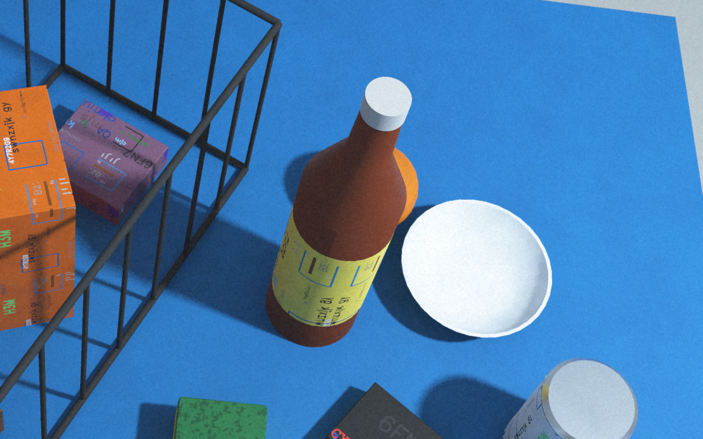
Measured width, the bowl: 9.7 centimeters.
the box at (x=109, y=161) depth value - 82 centimeters
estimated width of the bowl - 9.7 centimeters
